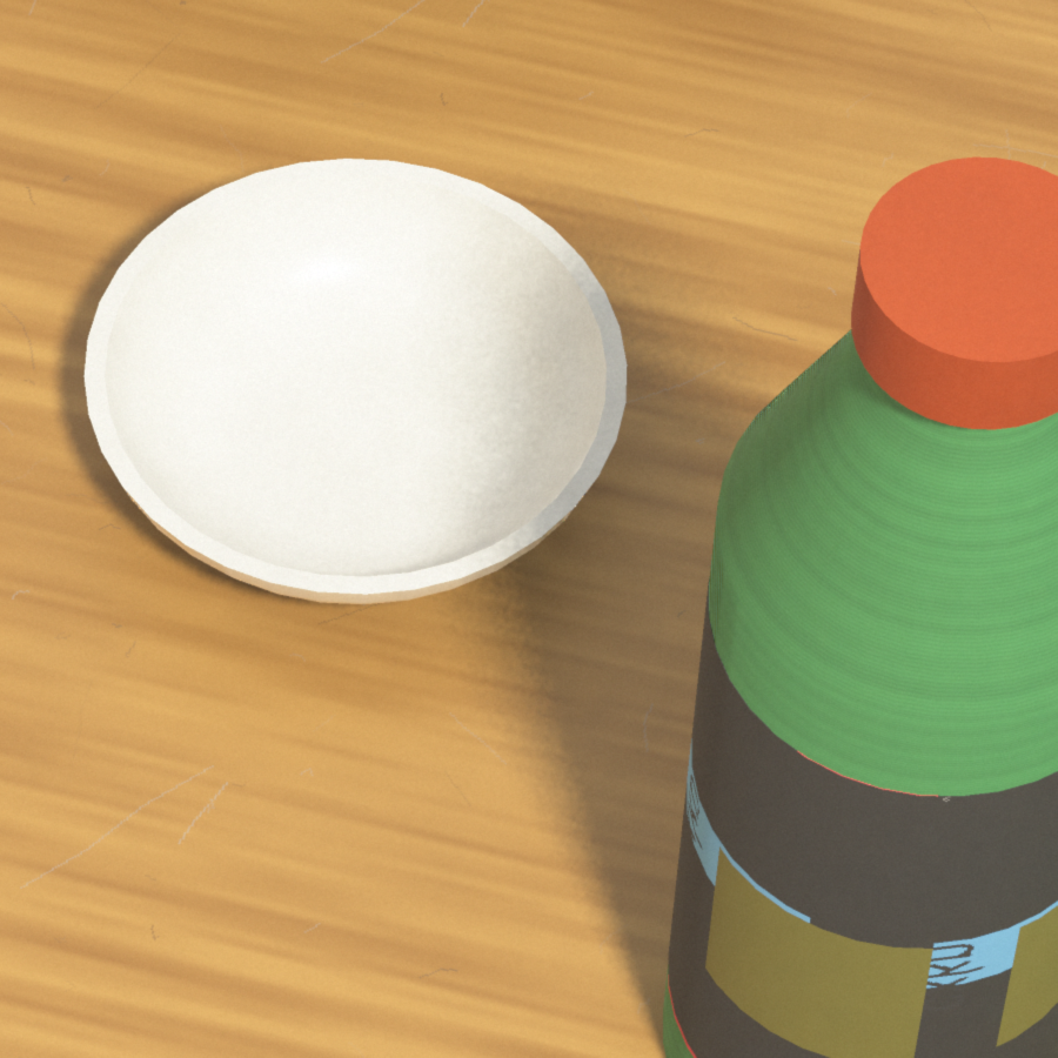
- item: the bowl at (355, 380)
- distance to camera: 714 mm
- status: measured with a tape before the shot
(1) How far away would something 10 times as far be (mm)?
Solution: 7140 mm.
